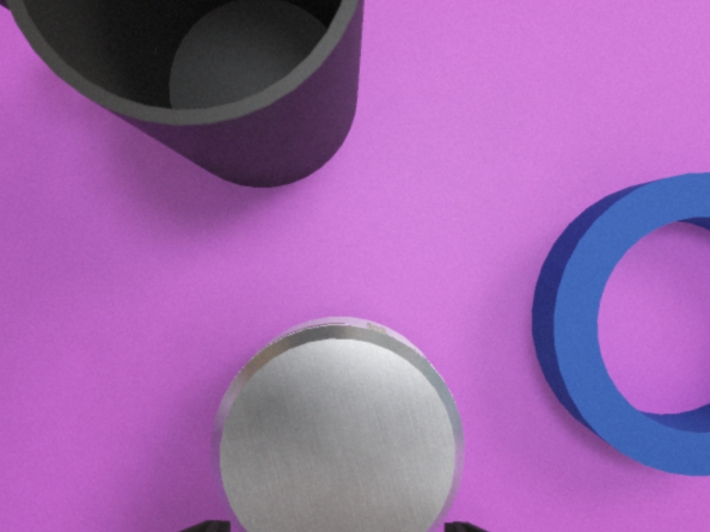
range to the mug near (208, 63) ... 21.5 cm
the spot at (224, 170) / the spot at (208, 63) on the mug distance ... 6 cm
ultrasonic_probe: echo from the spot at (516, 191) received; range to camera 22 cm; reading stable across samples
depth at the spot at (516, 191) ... 22 cm
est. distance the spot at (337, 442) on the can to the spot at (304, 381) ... 2.3 cm
